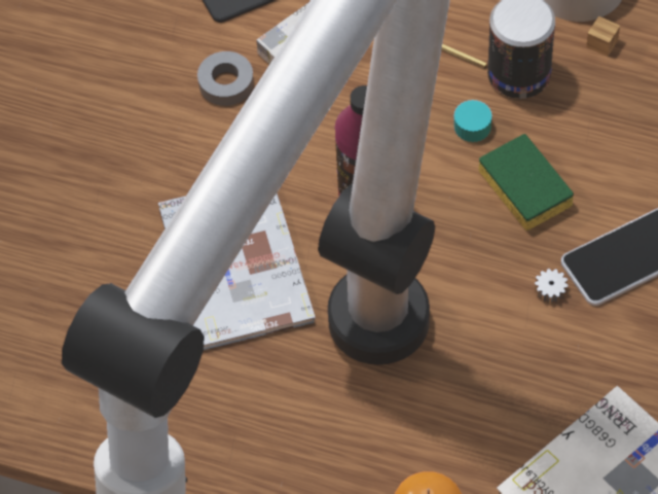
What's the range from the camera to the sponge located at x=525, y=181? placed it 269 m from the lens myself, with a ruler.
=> It looks closer to 269 cm, so I'd double-check that 269 m.
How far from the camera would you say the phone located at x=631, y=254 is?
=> 265 cm.
